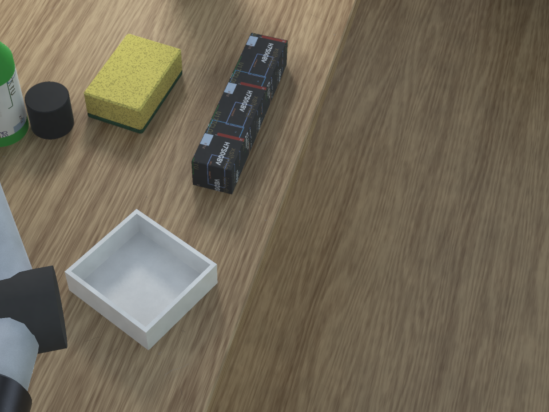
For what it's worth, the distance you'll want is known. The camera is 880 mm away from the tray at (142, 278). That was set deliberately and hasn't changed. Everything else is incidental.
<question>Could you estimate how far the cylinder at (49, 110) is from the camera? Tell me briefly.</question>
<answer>953 mm from the camera.</answer>
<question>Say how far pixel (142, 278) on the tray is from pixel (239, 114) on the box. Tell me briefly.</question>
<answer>Straight line: 189 mm.</answer>
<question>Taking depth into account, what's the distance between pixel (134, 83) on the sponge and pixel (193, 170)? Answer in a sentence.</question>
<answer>It comes to 118 mm.</answer>
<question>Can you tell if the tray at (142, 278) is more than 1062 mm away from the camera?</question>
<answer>nope</answer>
